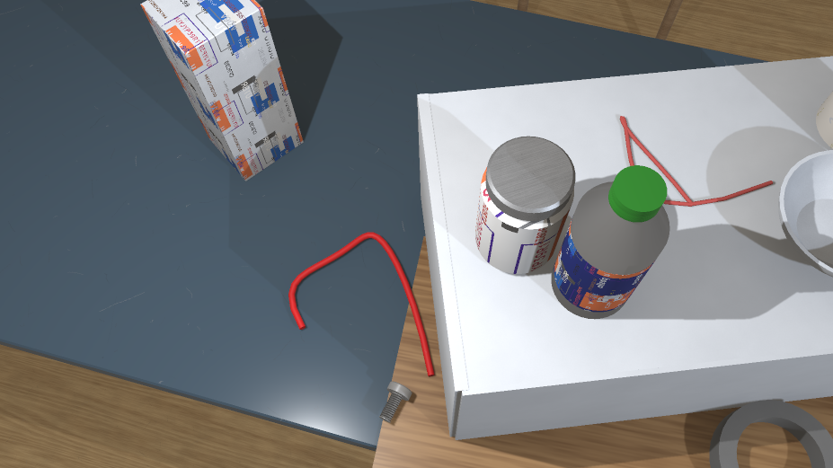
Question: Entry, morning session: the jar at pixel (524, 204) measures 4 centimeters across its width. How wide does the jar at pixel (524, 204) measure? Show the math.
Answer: True size ~ 4.0 cm (as stated)
So the width is 4.0 cm.
